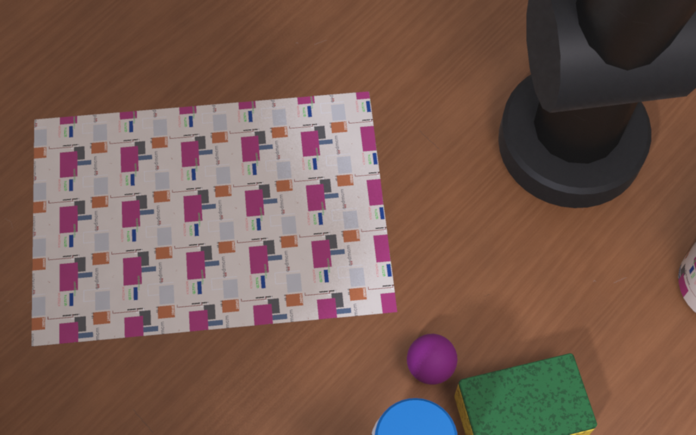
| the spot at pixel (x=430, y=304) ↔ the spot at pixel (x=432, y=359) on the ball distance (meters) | 0.071 |
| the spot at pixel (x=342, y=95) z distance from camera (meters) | 1.02 |
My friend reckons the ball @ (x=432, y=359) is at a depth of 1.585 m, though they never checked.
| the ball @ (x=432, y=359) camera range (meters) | 0.878 |
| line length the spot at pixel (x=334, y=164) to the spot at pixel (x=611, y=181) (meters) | 0.235 |
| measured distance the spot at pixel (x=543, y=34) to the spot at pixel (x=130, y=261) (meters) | 0.384 |
